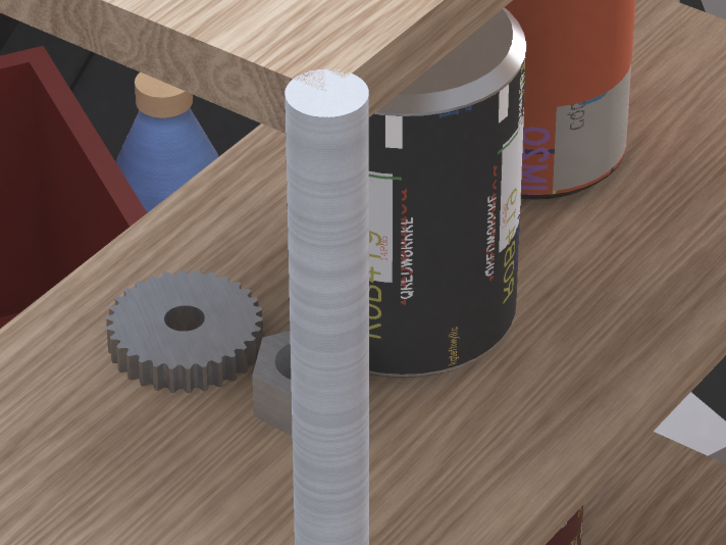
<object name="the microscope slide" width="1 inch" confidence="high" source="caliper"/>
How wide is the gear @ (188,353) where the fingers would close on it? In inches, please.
Around 2 inches
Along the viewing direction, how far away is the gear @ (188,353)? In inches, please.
Around 36.4 inches
